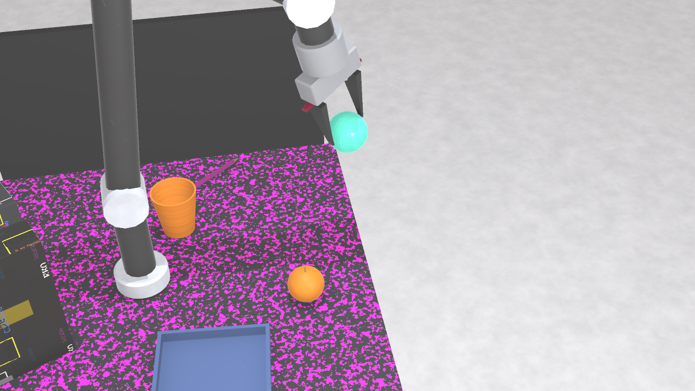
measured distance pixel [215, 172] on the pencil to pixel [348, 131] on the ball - 0.411 m
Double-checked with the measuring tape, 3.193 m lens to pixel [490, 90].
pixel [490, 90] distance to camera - 3.193 m
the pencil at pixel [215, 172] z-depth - 1.661 m
